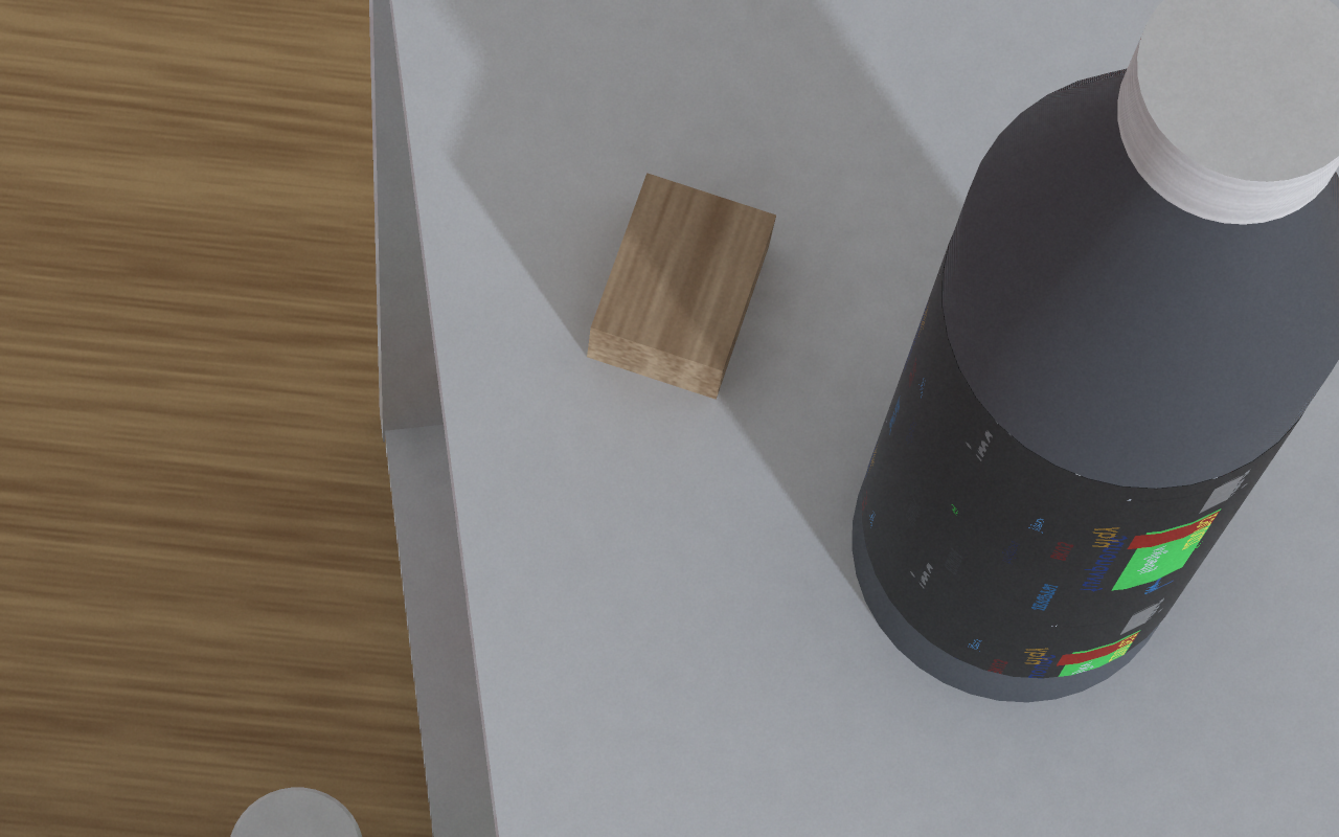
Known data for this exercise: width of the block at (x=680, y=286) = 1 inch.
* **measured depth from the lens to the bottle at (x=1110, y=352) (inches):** 19
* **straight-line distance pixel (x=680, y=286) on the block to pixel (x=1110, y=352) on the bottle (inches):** 6
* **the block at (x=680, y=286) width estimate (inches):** 1
